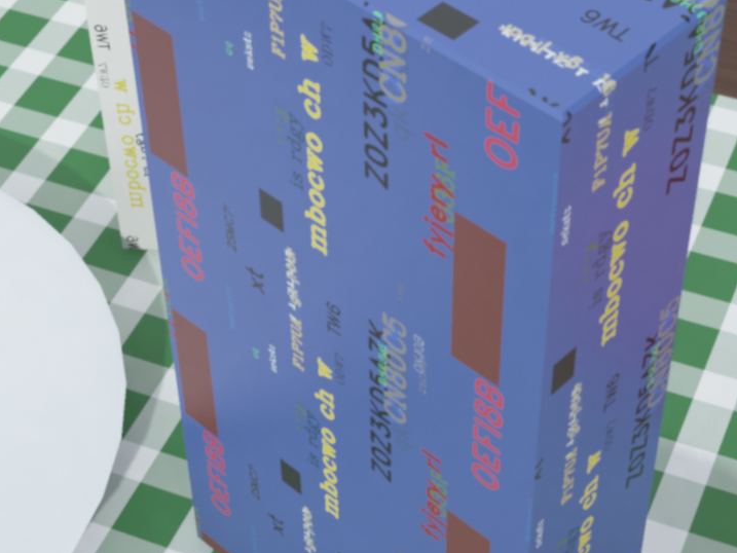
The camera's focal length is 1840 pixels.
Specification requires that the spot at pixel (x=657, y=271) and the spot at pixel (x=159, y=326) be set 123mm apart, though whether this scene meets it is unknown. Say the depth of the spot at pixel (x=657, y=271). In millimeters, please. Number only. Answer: 291
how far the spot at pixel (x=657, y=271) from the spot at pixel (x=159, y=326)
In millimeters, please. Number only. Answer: 195
